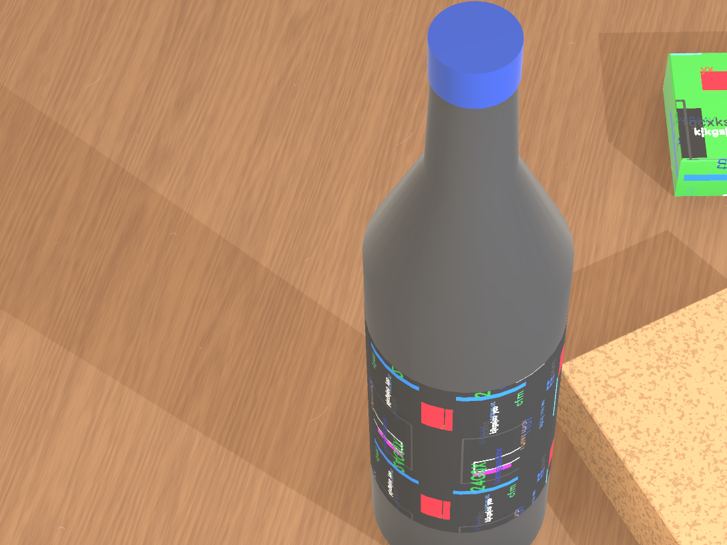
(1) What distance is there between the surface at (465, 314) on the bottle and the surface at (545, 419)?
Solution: 0.098 meters
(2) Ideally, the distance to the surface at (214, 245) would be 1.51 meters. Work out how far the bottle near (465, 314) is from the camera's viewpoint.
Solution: 0.687 meters
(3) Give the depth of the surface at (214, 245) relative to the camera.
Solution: 0.947 meters
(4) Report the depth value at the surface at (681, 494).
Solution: 0.818 meters
